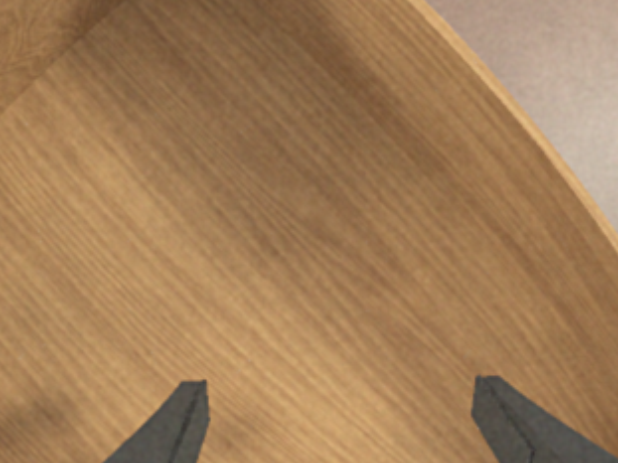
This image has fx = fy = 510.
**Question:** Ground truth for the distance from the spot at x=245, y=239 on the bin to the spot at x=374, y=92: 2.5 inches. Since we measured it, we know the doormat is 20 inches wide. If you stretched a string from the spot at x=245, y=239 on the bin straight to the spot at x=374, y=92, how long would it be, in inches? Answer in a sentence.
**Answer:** No need to estimate: it's 2.5 inches.

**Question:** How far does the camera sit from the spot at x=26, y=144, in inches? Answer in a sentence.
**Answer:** It's 6.2 inches away.

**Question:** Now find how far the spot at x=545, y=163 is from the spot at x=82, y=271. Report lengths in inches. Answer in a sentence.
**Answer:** I get 5.6 inches.

